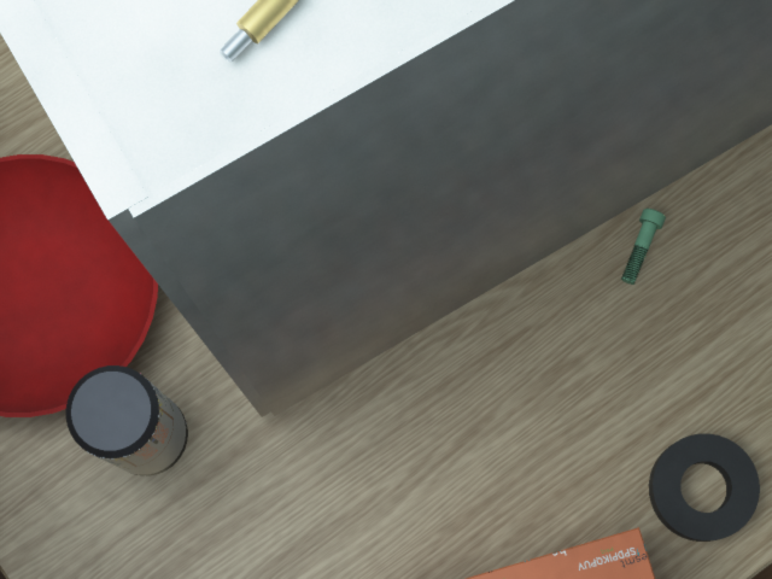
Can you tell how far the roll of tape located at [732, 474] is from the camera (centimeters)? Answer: roughly 105.1 centimetres
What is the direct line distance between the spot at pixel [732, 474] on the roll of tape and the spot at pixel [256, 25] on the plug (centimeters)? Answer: roughly 61 centimetres
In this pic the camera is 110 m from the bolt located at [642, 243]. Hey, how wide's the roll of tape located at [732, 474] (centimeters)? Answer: roughly 6.8 centimetres
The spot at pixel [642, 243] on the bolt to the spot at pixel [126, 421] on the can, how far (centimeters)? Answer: roughly 35.7 centimetres
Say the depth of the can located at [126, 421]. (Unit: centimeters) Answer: roughly 94.7 centimetres
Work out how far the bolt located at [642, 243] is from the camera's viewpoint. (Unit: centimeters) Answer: I think there's been a mix-up: it looks like 108.6 centimetres, not 110 m.
